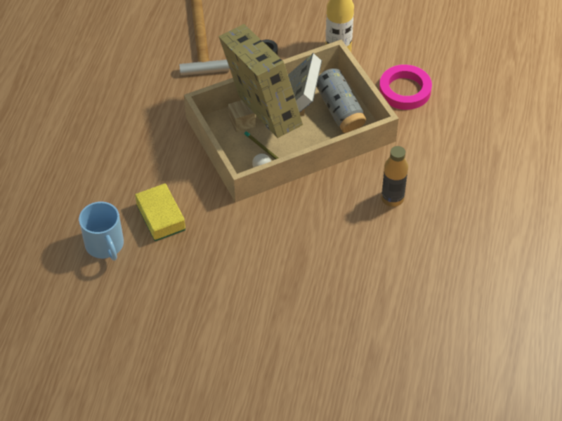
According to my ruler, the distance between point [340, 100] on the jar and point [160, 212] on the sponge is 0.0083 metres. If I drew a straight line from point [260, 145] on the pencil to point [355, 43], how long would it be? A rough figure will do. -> 0.4 metres
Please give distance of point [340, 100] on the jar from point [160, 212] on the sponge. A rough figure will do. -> About 0.5 metres, going by the photo. Is 0.0083 metres a typo?
